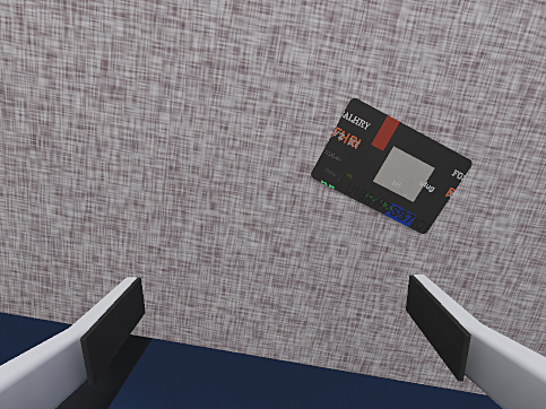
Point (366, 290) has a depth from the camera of 20.6 centimeters.
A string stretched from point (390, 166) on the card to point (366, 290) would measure 8.7 centimeters.
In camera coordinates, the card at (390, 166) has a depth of 18.4 centimeters.
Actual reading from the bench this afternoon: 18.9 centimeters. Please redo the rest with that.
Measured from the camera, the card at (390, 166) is 18.9 centimeters away.
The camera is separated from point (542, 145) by 18.3 centimeters.
